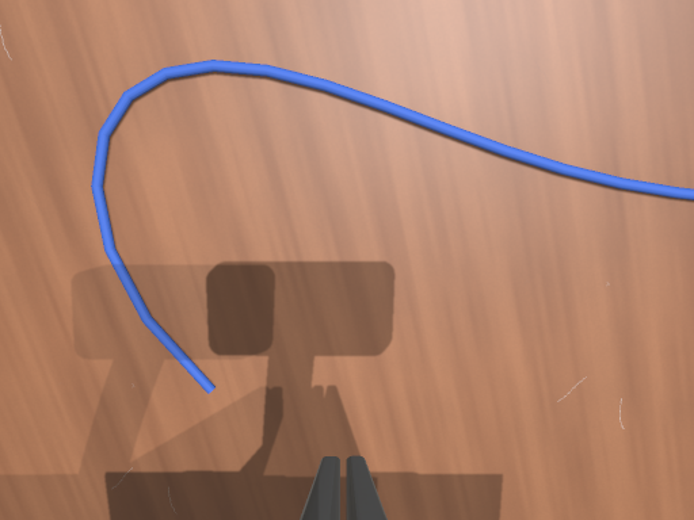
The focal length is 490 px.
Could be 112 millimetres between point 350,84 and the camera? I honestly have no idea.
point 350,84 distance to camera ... 142 millimetres.
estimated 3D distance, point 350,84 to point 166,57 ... 54 millimetres.
